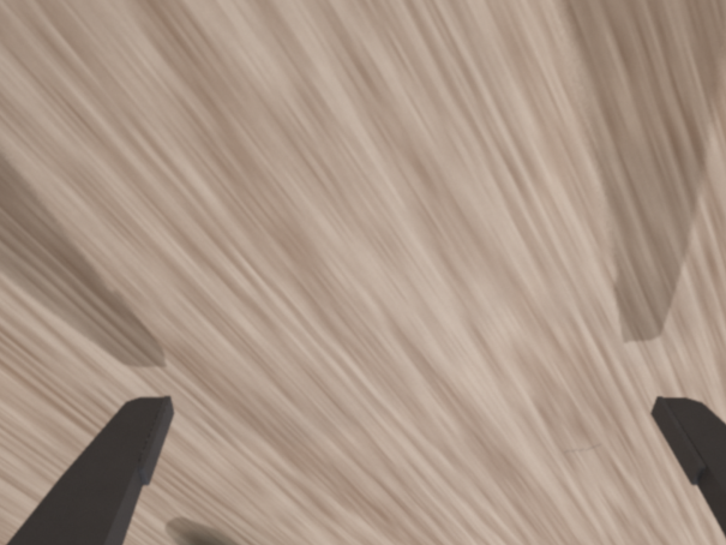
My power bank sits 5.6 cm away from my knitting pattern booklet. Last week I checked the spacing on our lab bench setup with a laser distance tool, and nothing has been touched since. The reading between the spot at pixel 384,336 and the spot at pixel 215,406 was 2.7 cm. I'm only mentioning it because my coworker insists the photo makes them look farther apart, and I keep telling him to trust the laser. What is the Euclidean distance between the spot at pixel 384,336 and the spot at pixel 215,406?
2.7 cm
